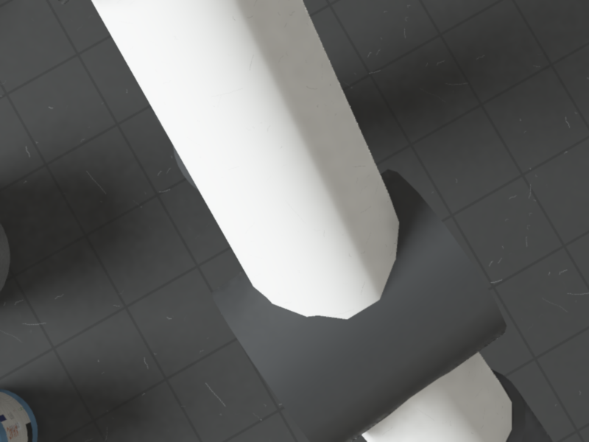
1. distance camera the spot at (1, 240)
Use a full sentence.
The range from the camera to the spot at (1, 240) is 75.7 centimetres.
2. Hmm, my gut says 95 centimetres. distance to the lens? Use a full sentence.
The spot at (1, 240) has a depth from the camera of 75.7 centimetres.
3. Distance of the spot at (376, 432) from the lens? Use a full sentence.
The spot at (376, 432) is at a depth of 37.4 centimetres.
